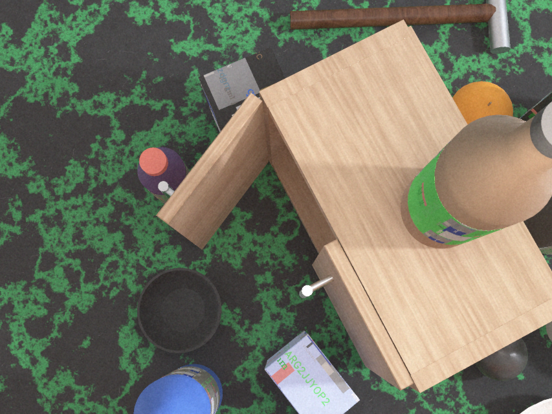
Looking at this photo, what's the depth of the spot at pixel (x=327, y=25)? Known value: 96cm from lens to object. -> 96cm
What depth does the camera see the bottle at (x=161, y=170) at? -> 77.9cm
